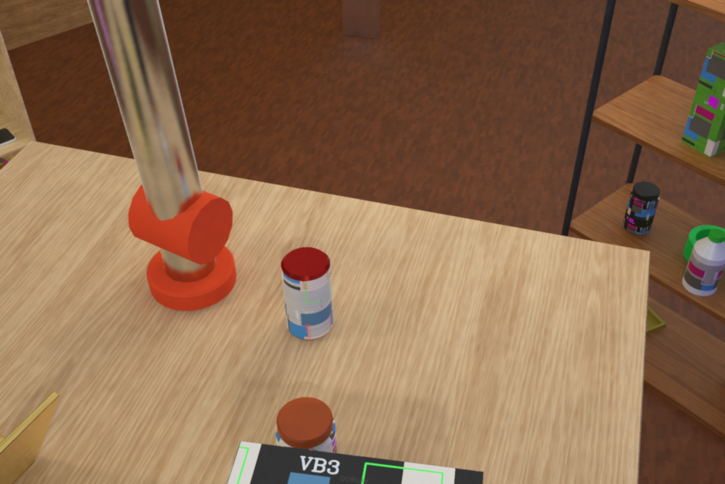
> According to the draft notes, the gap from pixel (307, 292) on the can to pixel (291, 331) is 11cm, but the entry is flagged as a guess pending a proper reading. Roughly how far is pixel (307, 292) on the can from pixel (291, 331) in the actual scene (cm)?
9.1
